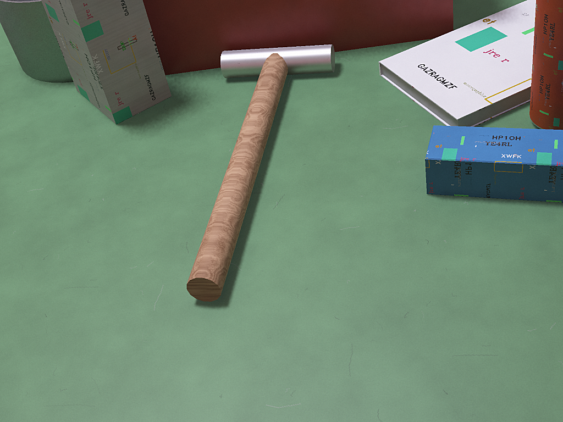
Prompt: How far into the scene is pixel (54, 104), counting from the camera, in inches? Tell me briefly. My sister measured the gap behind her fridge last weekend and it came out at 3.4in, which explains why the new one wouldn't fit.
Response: Roughly 31.2in from the viewpoint.

